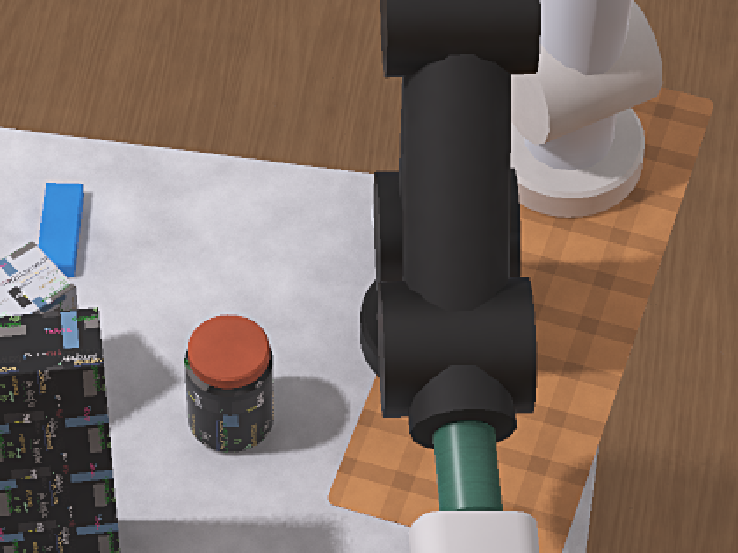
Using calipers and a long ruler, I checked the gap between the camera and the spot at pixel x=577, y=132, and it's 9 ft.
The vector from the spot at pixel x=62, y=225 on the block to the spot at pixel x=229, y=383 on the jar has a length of 1 ft.
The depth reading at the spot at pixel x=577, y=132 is 9 ft.
